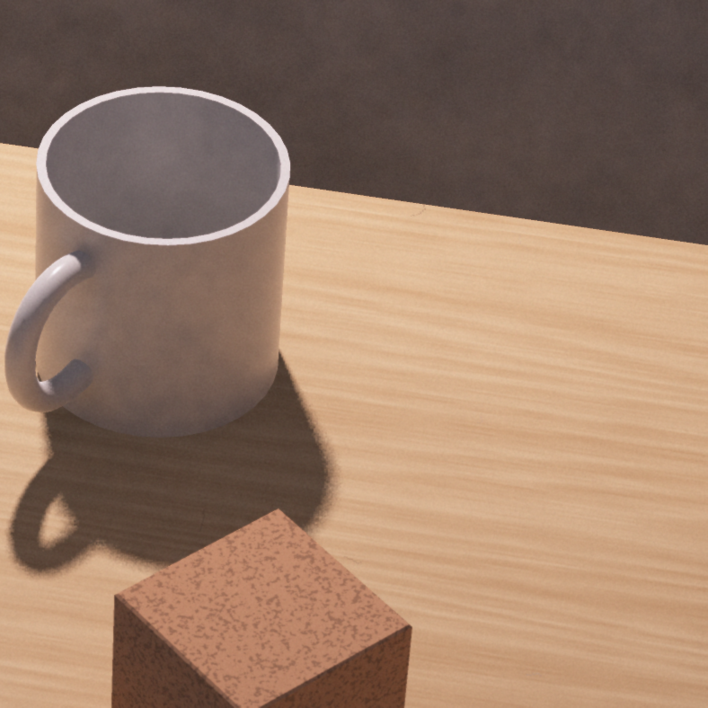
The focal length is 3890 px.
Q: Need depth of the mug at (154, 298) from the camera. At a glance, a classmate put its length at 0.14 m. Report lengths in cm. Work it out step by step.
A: Actual size ≈ 11.6 cm
Endpoints: (128, 434), (185, 89)
Size in pixels = sqrt((185 - 128)^2 + (434 - 89)^2) = 350 px
Depth = focal length * actual size / size in pixels = 3890 * 11.6 / 350 = 128.9 cm
